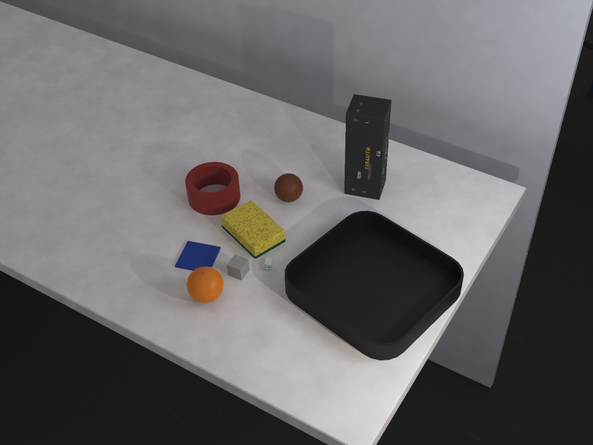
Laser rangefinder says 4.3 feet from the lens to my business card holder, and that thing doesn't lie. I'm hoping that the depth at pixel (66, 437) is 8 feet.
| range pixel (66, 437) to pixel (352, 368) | 4 feet |
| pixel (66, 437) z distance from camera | 7 feet |
